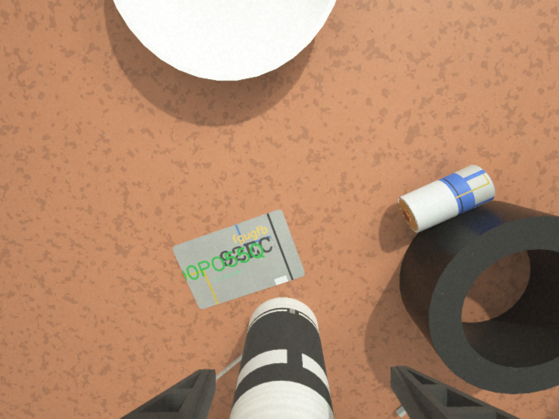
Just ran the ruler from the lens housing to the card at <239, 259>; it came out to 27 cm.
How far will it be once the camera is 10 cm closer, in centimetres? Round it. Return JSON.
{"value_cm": 17}
